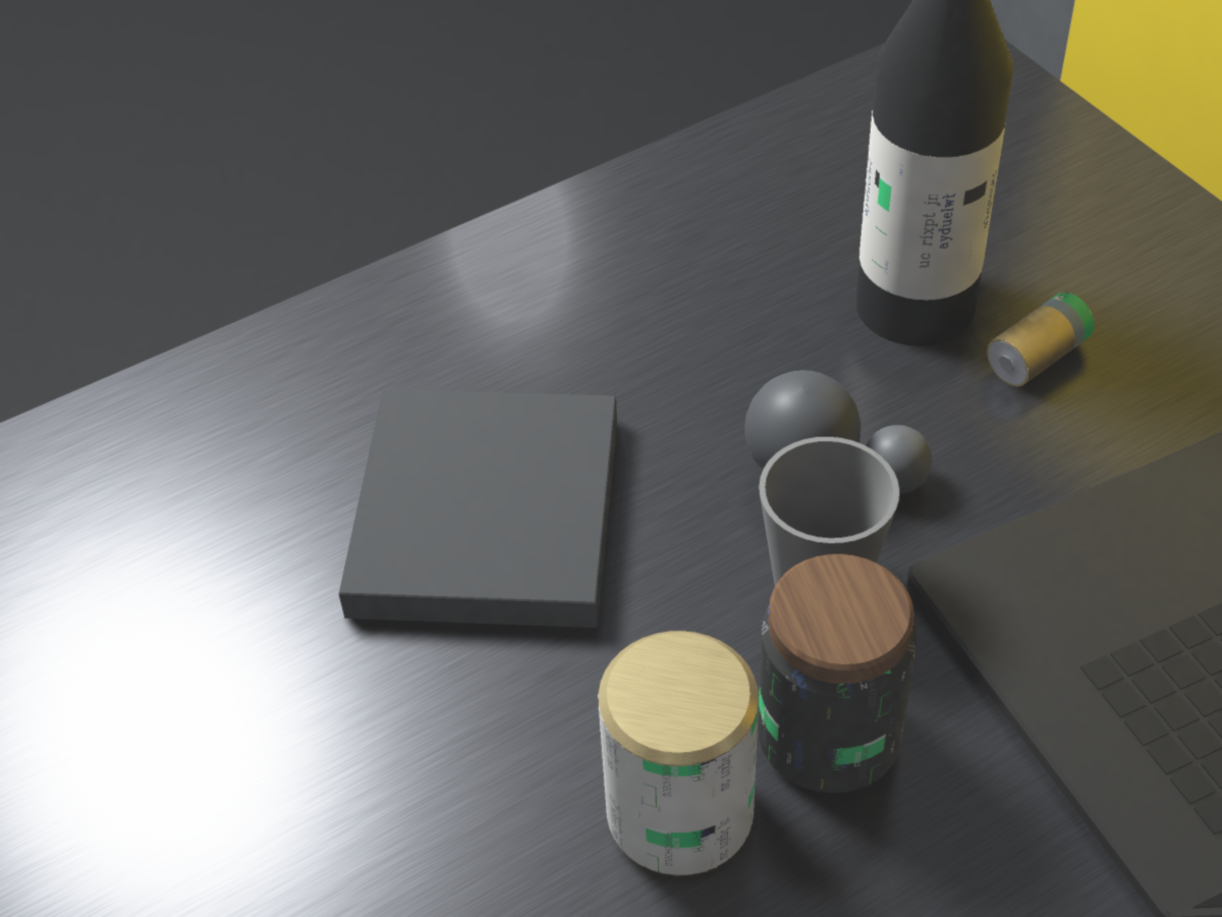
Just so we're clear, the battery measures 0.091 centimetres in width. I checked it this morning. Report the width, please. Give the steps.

0.091 centimetres can't be right, so I'll go by the picture.
Depth ≈ 108.7 cm
Endpoints: (1024, 316), (1055, 360)
Size in the image = √((1055 - 1024)² + (360 - 316)²) = 54 px
Focal length ≈ 1800 px
Actual size = depth · size in the image / focal length = 108.7 · 54 / 1800 = 3.3 cm
